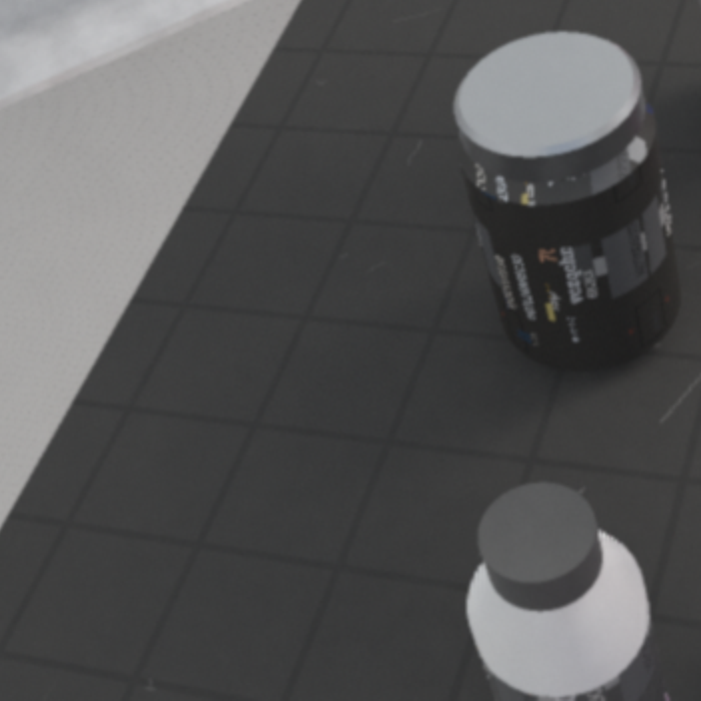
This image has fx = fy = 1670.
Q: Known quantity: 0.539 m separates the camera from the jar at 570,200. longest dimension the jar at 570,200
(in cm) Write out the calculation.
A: Distance from the camera = 53.9 cm (from the question)
Edges: (539, 34), (594, 367)
Size in pixels = √((594 - 539)² + (367 - 34)²) = 338 px
Real size = distance from the camera · size in pixels / focal length = 53.9 · 338 / 1670 = 10.9 cm
